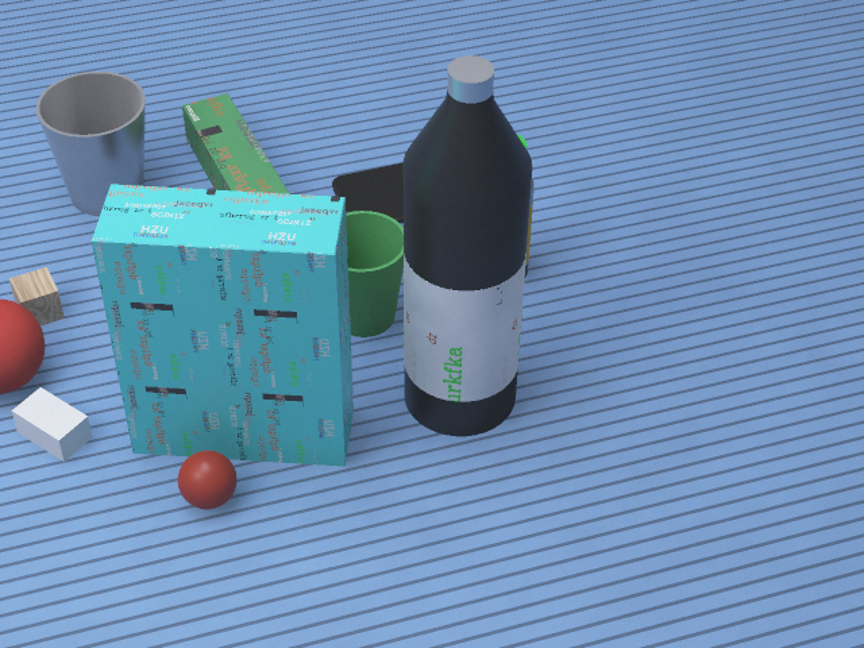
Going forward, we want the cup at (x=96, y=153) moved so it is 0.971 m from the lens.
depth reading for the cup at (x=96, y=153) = 1.295 m
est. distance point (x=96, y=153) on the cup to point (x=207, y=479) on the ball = 0.342 m
